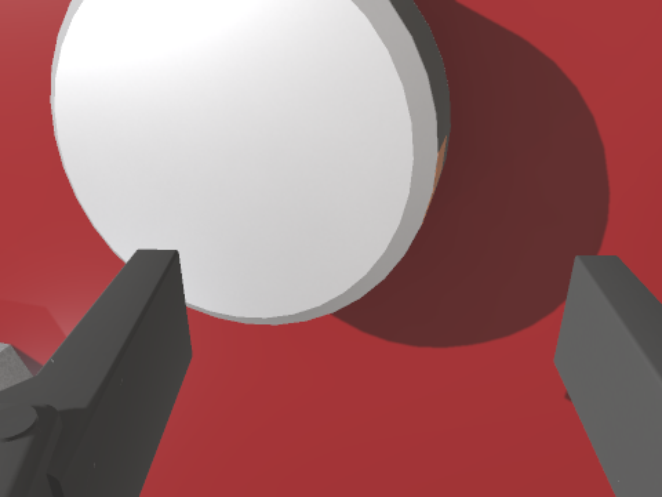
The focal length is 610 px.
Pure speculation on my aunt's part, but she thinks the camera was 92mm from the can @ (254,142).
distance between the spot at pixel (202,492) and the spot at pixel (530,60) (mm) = 175
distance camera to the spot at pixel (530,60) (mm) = 134
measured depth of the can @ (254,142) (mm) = 121
